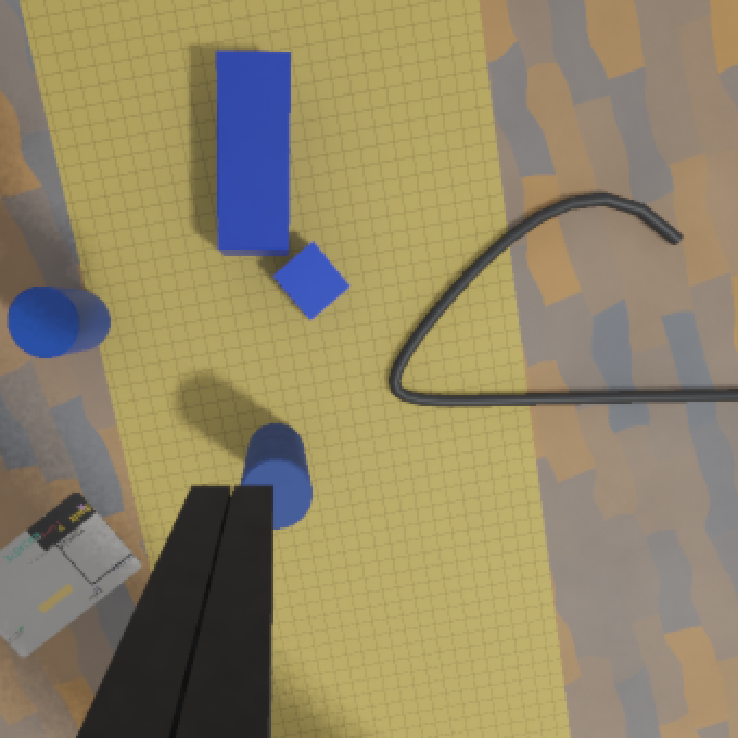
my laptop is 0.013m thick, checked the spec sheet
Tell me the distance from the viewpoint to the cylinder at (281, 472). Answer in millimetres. It's 240 mm away.
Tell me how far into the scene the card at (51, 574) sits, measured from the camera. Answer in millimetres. It's 306 mm away.
